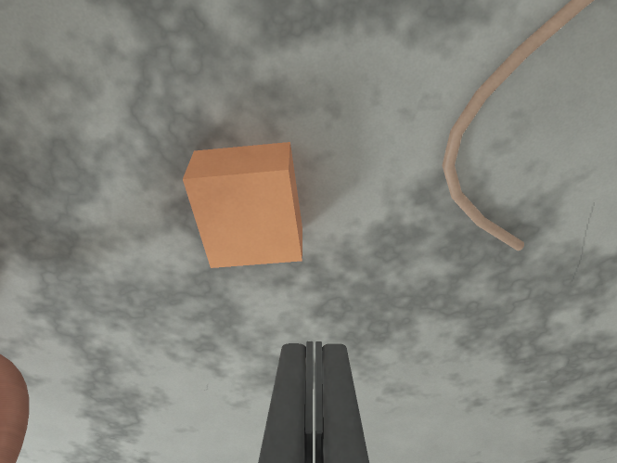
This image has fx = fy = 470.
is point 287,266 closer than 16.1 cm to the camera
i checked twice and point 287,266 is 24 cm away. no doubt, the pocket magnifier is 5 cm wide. nope
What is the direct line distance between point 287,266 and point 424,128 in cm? 9.7
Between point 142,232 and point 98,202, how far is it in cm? 2.4
